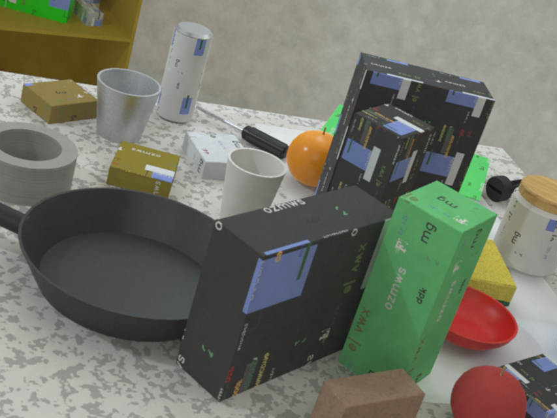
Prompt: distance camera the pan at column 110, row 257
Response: The depth is 1080 mm.

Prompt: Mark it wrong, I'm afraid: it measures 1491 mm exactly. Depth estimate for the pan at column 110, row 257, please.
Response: You said it's 1491 mm.

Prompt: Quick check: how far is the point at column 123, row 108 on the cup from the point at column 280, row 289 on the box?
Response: It comes to 666 mm.

